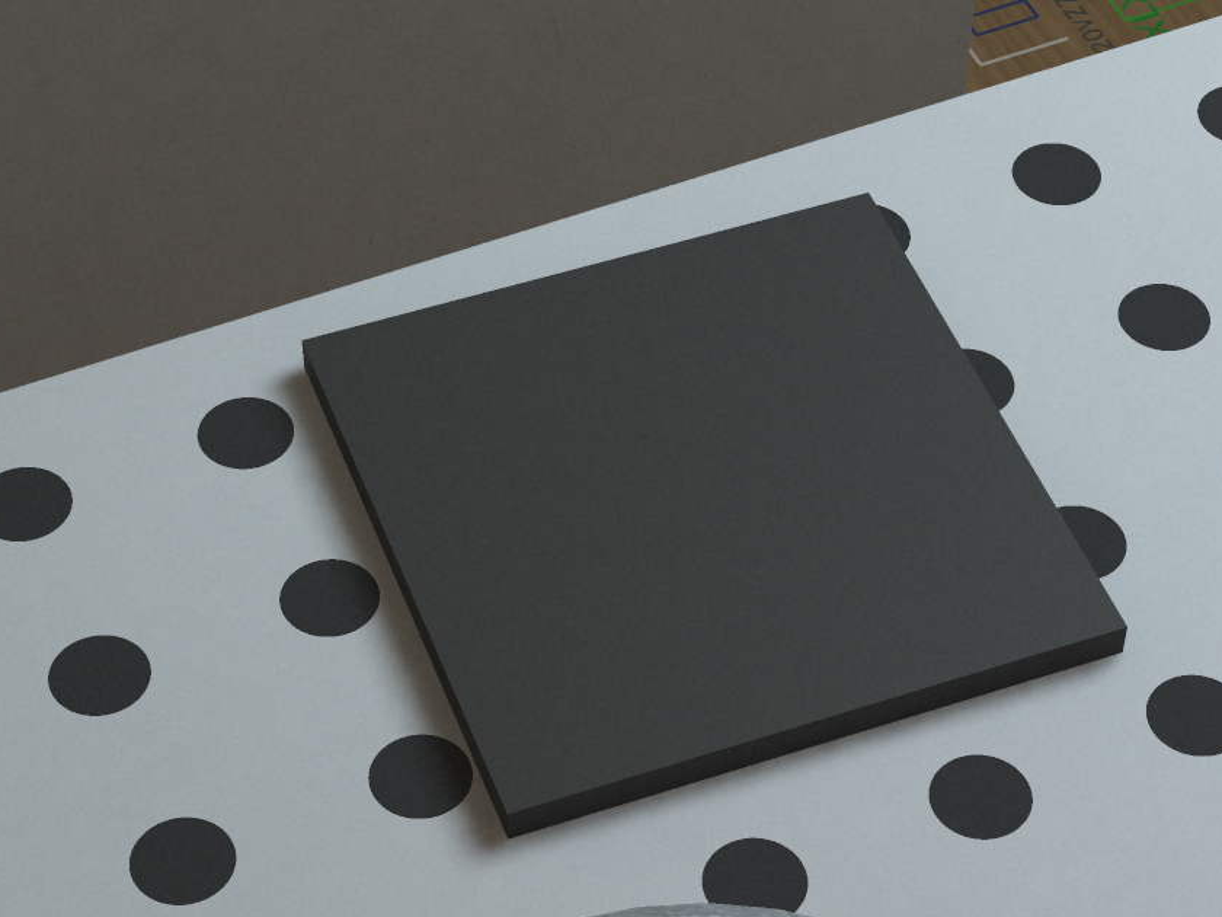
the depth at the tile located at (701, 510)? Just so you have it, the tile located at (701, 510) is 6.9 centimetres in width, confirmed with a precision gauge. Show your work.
Physical size ≈ 6.9 cm (as stated)
Endpoints: (401, 591), (997, 409)
Size in pixels = √((997 − 401)² + (591 − 409)²) = 623 px
Focal length ≈ 3480 px
Depth = focal length × physical size ÷ size in pixels = 3480 × 6.9 ÷ 623 = 38.5 cm
